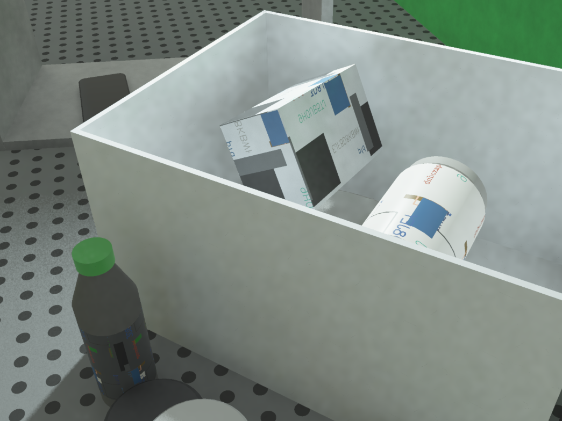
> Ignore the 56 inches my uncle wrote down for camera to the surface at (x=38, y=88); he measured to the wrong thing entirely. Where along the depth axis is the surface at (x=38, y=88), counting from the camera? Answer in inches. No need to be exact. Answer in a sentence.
The surface at (x=38, y=88) is at a depth of 40 inches.
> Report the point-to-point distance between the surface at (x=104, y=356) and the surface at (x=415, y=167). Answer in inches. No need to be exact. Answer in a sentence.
The Euclidean distance from the surface at (x=104, y=356) to the surface at (x=415, y=167) measures 12 inches.
